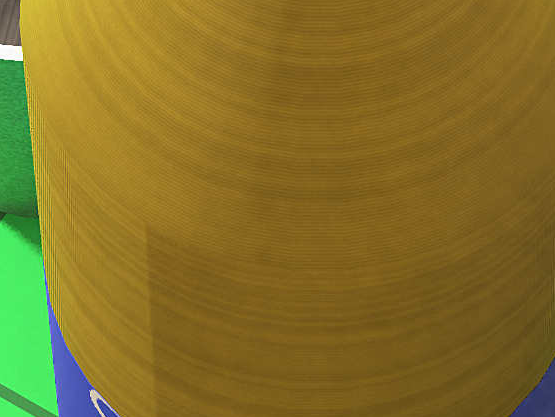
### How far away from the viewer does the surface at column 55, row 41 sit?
around 0.651 meters

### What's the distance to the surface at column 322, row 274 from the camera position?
around 0.645 meters

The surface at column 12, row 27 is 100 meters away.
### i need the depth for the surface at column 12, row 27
That 100 meters doesn't fit this picture. I'd estimate 0.925 meters.

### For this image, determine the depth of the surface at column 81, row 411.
around 0.738 meters

